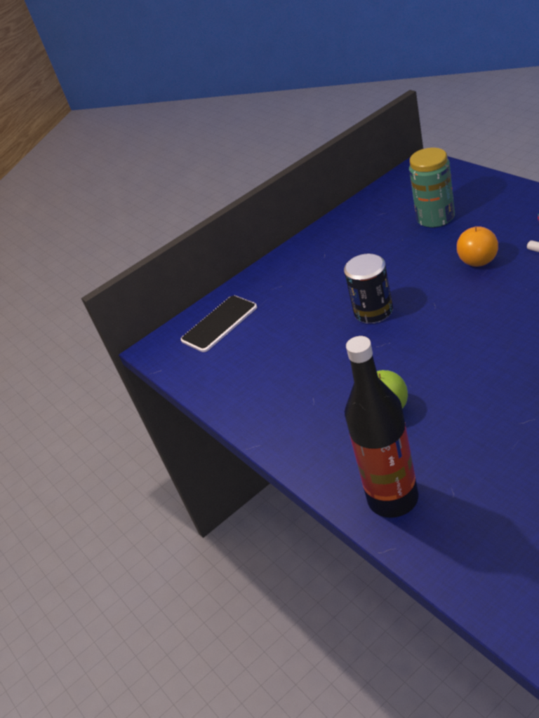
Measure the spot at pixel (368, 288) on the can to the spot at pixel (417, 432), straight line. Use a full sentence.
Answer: The straight-line distance between the spot at pixel (368, 288) on the can and the spot at pixel (417, 432) is 0.297 meters.
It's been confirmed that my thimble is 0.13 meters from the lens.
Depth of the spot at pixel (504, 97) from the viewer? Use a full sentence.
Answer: The camera is separated from the spot at pixel (504, 97) by 3.327 meters.
